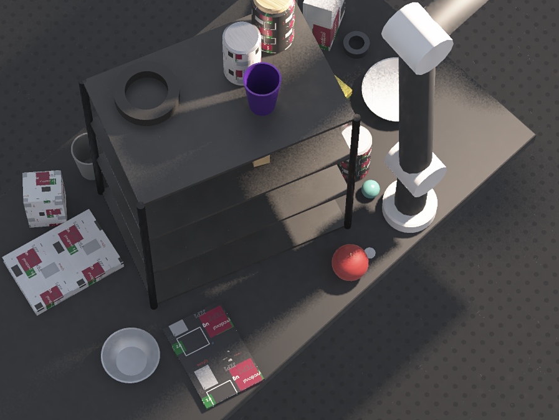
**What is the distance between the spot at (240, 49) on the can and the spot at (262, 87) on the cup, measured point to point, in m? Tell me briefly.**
approx 0.11m

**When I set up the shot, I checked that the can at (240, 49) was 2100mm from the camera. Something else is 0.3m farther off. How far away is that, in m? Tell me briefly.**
Going by the figure you gave, it's 2.4m.

